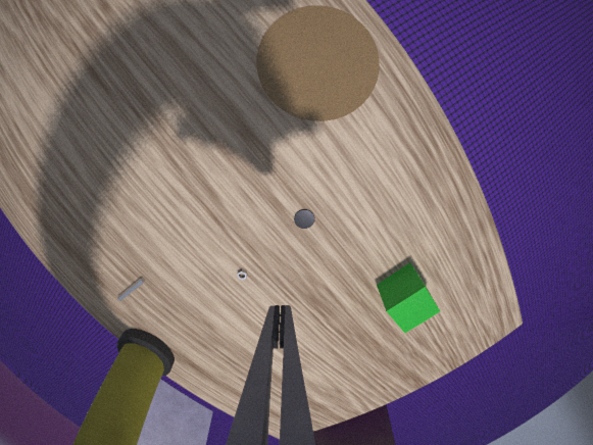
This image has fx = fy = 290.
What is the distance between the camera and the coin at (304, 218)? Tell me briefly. It's 27 cm away.
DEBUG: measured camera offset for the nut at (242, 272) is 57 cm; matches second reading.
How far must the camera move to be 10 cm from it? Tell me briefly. Going by the figure you gave, it's 47 cm.
